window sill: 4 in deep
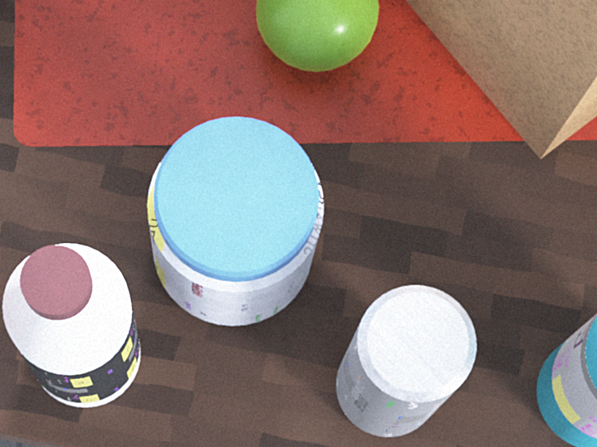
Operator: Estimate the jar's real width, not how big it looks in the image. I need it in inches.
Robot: 3.2 in.
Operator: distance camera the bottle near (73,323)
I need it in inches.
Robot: 28.5 in.
